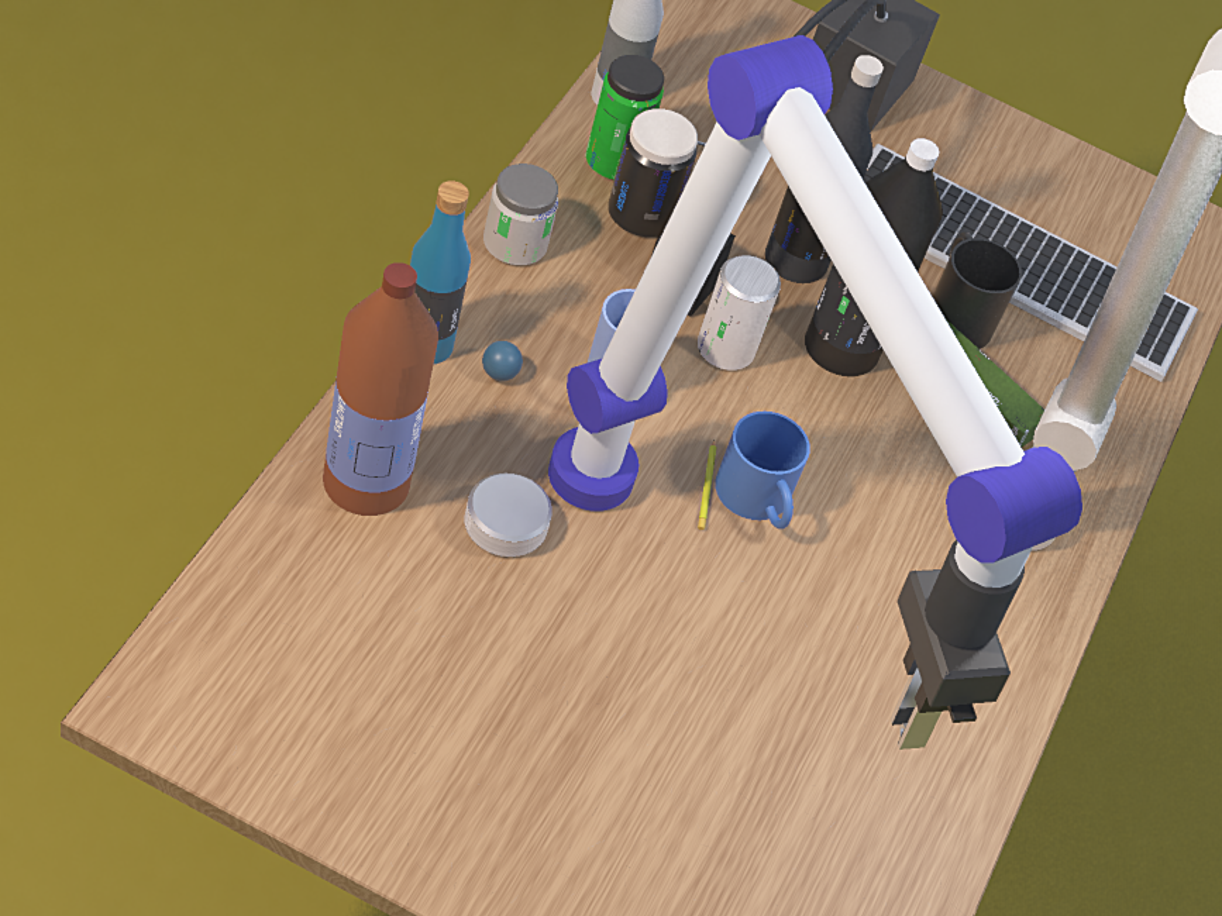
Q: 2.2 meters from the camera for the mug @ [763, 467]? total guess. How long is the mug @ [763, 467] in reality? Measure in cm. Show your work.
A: Depth ≈ 225.8 cm
Edge pixels: (747, 517), (780, 415)
Size in pixels = sqrt((780 - 747)^2 + (517 - 415)^2) = 107 px
Focal length ≈ 2170 px
True size = depth * size in pixels / focal length = 225.8 * 107 / 2170 = 11.1 cm
